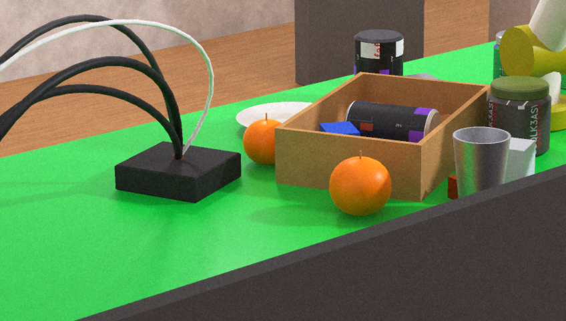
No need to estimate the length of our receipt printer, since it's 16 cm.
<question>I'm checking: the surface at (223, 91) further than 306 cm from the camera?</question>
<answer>Yes</answer>
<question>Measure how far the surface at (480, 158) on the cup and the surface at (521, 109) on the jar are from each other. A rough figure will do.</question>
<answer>It comes to 25 cm.</answer>
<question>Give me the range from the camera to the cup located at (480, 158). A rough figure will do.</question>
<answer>Roughly 183 cm from the viewpoint.</answer>
